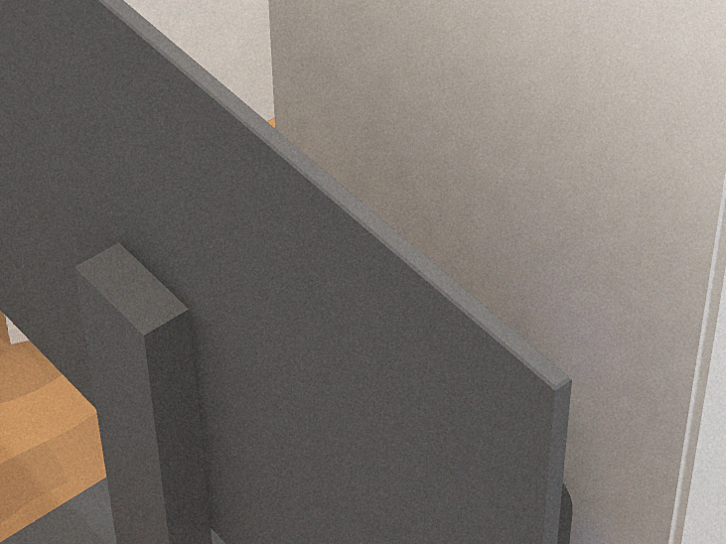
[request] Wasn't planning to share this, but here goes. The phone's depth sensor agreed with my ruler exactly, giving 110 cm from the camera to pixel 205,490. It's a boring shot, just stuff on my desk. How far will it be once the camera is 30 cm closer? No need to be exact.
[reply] Going by the figure you gave, it's 80 cm.
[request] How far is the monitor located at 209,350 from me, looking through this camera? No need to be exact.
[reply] It's 101 cm away.
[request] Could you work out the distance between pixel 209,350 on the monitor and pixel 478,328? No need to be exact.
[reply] Straight line: 25 cm.
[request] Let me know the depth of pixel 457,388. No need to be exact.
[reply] 83 cm.
